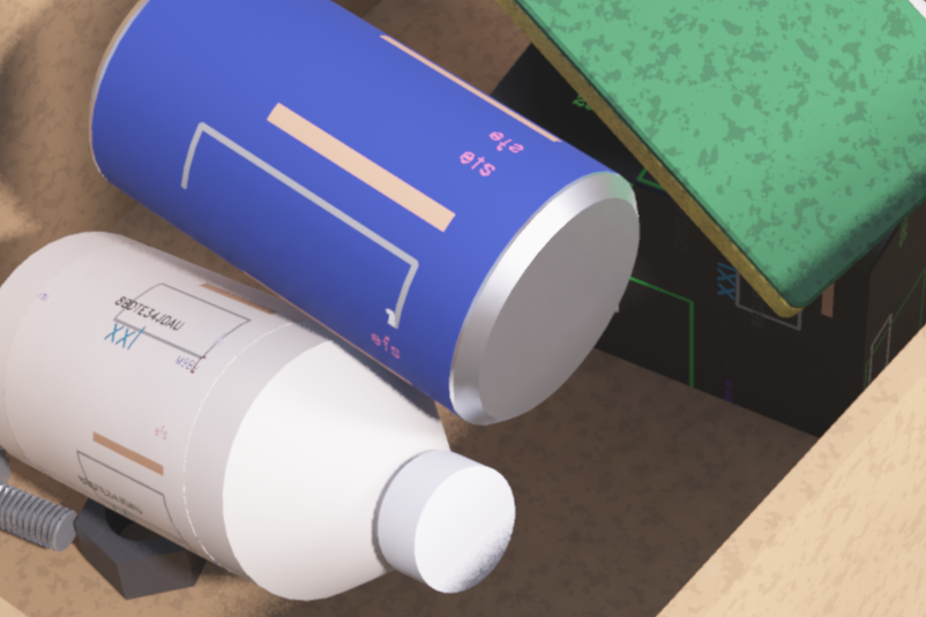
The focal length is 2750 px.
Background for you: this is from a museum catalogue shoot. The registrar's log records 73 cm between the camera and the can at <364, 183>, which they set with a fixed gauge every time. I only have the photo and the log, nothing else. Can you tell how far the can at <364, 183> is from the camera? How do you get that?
Distance ≈ 73.0 cm (your figure)
No estimate is needed, so the answer is 73.0 cm.
